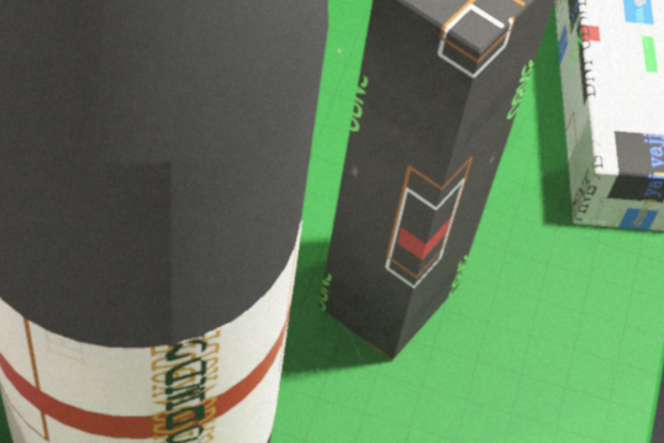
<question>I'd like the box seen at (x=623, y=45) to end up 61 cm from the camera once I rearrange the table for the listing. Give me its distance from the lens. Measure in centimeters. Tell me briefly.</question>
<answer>Estimated at 57.2 cm.</answer>
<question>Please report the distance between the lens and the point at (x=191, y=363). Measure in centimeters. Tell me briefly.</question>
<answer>35.2 cm or so.</answer>
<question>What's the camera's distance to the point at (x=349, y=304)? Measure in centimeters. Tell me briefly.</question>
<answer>About 51.1 cm.</answer>
